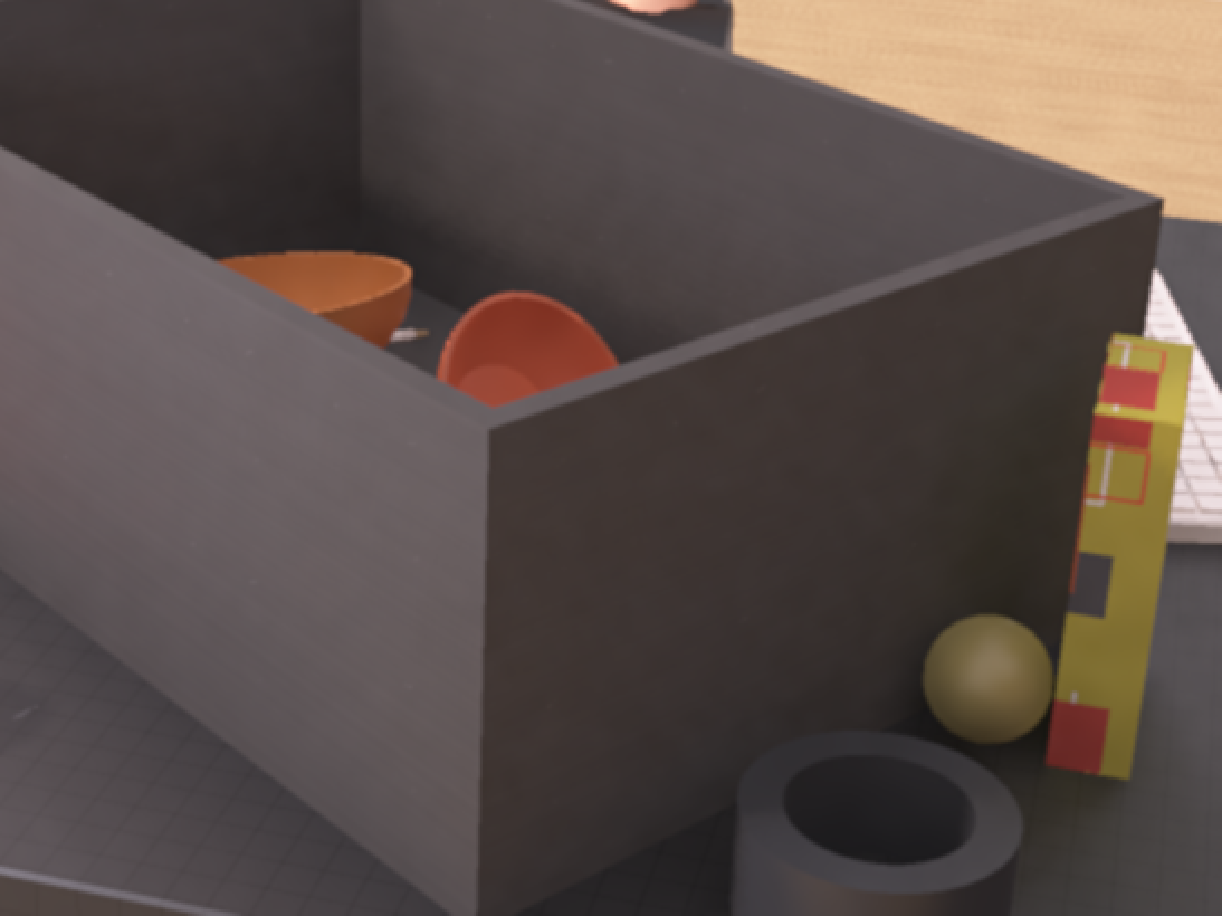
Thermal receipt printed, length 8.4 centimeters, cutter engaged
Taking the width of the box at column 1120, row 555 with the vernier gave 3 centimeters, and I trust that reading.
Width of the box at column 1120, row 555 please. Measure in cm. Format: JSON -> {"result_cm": 3}
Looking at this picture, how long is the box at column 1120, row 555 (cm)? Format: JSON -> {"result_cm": 16.1}
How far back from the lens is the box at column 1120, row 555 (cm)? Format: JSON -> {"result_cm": 86.5}
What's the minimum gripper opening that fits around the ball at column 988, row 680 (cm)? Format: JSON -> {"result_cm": 4.6}
